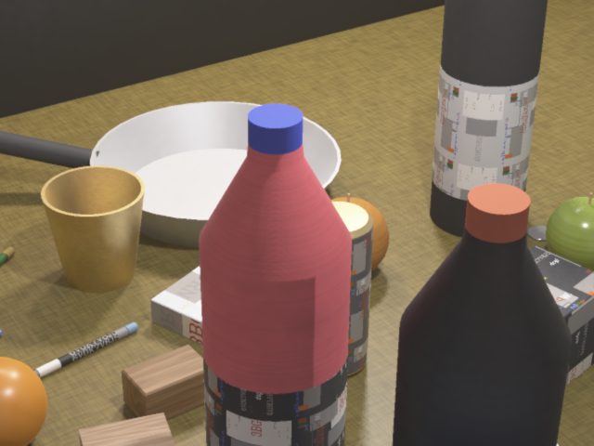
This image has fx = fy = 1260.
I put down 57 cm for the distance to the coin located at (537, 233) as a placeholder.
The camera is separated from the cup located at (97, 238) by 105 cm.
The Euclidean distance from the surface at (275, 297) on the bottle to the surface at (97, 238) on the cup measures 39 cm.
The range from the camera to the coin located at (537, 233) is 117 cm.
